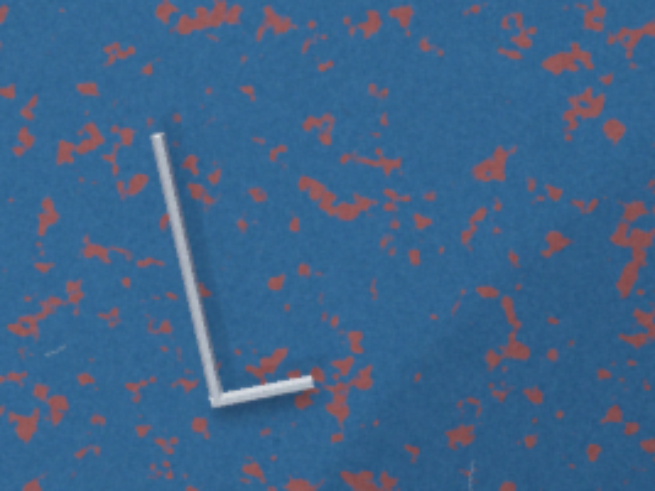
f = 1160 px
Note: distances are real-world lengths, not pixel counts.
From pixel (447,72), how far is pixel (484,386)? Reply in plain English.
I get 80 mm.
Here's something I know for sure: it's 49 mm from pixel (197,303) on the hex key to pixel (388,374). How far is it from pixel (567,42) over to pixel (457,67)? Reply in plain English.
24 mm
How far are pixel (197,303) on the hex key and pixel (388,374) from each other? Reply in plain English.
The stated value is 49 mm.
